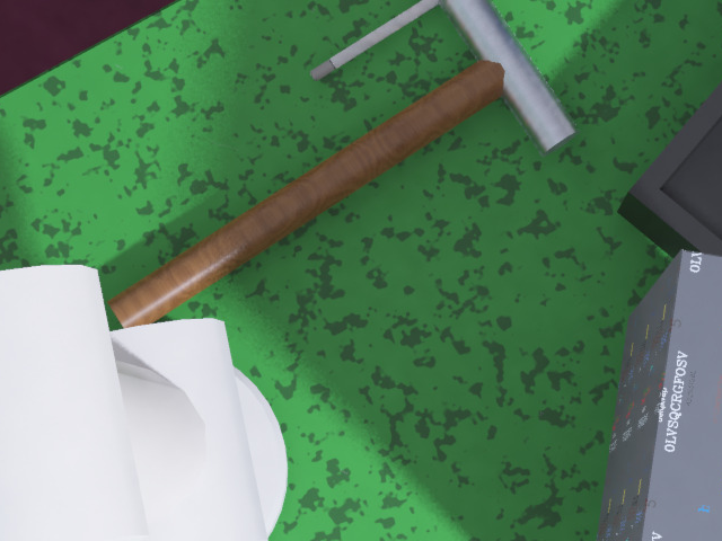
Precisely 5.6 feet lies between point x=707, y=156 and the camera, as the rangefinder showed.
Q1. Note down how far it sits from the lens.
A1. From what you told me, 5.6 feet.

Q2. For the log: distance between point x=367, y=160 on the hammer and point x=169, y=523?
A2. I get 1 foot.

